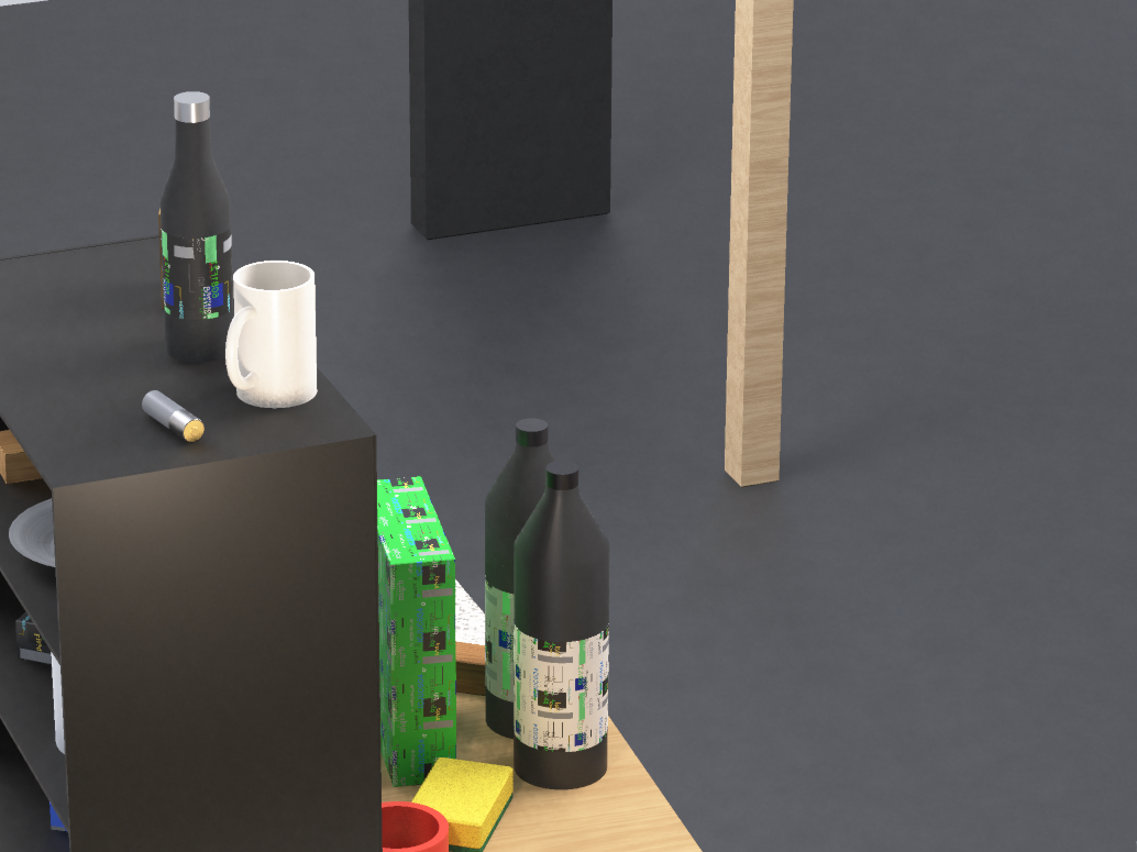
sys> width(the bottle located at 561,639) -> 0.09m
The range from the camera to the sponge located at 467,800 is 3.93m.
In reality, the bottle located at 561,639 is 0.09m wide.
